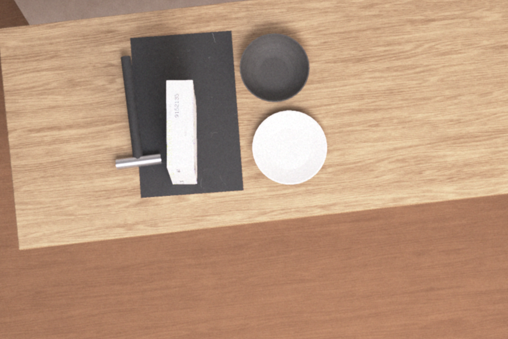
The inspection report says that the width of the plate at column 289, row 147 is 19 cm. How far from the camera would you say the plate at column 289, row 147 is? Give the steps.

Actual size ~ 19.0 cm (given)
Opposite edges: (252, 147), (326, 147)
Size in pixels = 326 - 252 = 74 px
Focal length ~ 1260 px
Distance from the camera = focal length * actual size / size in pixels = 1260 * 19.0 / 74 = 323.5 cm
